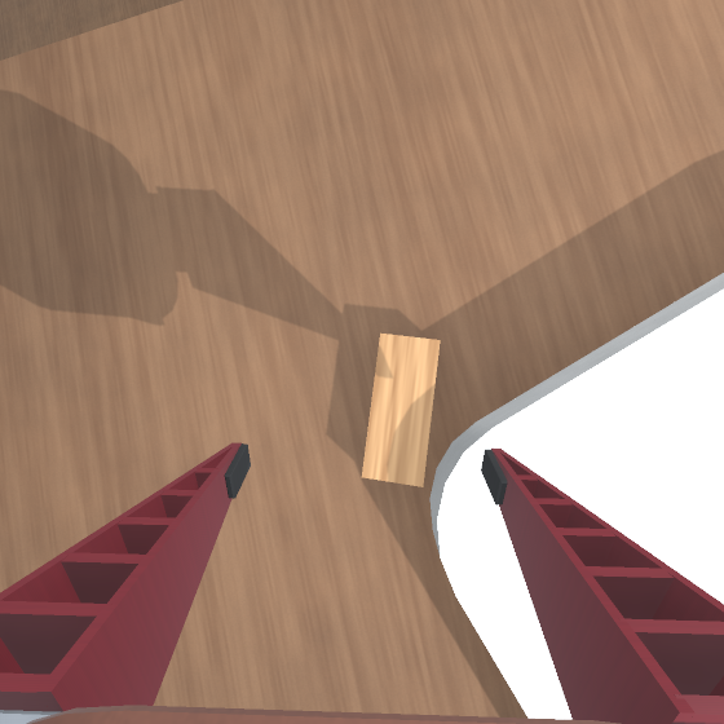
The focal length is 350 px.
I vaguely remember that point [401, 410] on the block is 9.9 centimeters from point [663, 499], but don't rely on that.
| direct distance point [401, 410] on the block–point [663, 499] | 10.8 centimeters. |
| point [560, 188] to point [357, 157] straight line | 9.2 centimeters. |
